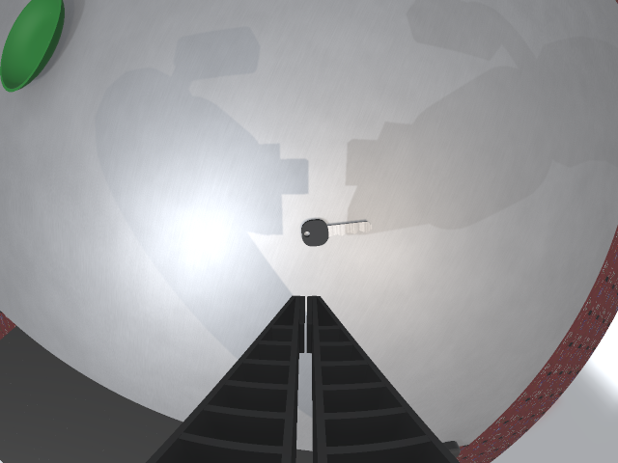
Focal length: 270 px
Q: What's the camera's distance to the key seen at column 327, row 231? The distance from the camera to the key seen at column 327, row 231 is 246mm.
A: 246mm
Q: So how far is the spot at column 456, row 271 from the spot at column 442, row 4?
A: about 303mm
